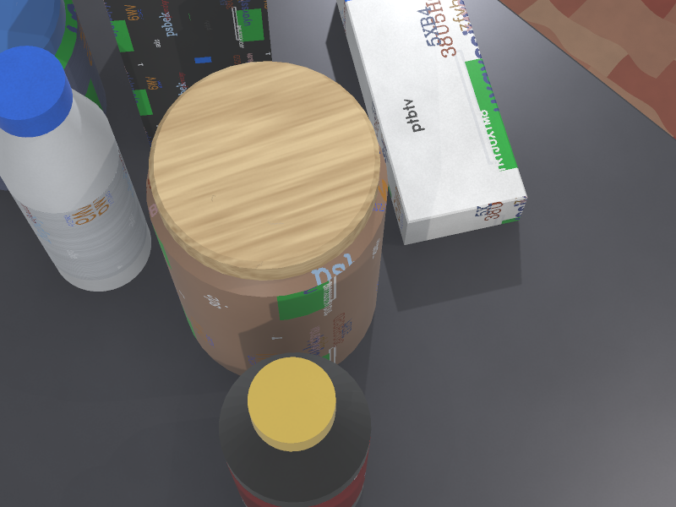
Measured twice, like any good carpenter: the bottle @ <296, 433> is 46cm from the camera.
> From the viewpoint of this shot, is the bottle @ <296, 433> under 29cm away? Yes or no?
no
